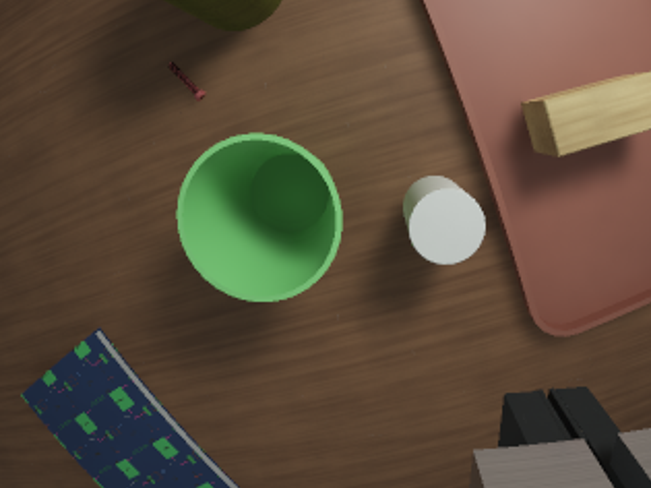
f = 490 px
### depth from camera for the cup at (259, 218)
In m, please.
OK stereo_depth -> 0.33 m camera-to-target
0.33 m

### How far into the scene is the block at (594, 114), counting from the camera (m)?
0.246 m

